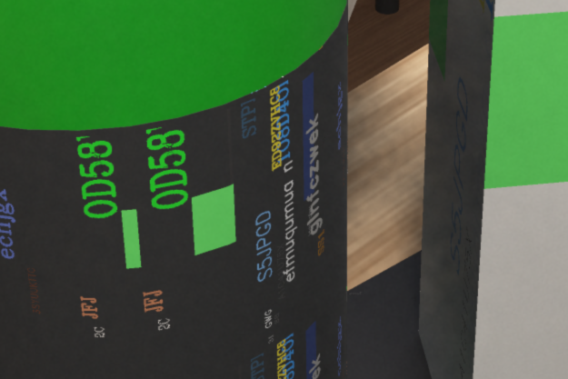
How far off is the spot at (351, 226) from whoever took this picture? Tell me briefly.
The spot at (351, 226) sits about 0.501 m away.
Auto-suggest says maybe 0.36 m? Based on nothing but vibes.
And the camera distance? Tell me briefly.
That's 0.501 m.
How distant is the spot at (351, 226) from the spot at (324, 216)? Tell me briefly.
It's about 0.197 m.
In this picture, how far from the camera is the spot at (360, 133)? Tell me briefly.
That's 0.54 m.
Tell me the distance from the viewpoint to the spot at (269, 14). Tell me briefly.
Its depth is about 0.267 m.
